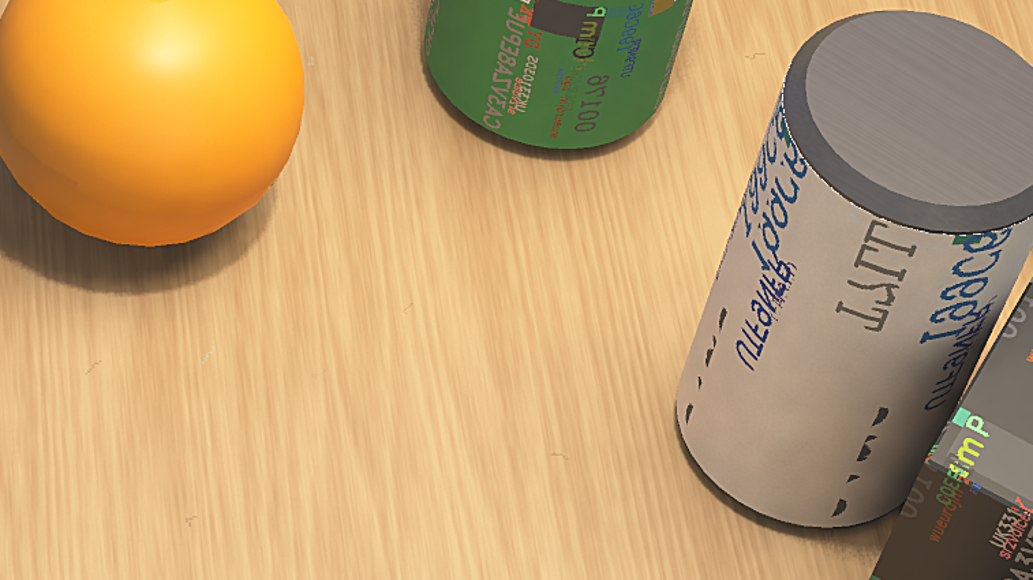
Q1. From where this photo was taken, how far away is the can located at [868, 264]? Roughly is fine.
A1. 26 in

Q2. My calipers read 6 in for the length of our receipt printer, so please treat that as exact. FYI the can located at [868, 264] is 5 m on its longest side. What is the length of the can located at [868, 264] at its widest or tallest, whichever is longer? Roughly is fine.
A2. Roughly 5 in. The 5 m figure must have the wrong number or unit.

